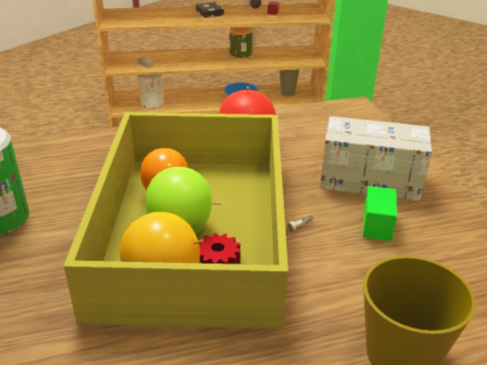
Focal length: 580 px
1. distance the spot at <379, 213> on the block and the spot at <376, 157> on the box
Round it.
0.09 m
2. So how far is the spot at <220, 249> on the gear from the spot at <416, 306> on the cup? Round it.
0.21 m
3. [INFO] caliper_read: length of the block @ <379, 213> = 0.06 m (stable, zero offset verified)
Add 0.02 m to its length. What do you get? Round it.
0.08 m
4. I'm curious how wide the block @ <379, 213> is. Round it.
0.03 m
